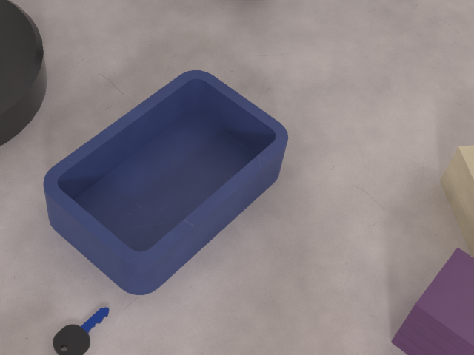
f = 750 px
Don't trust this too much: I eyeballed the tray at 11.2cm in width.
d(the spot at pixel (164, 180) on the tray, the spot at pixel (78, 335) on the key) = 11.6cm
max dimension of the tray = 14.2cm
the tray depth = 47.9cm
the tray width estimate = 9.3cm
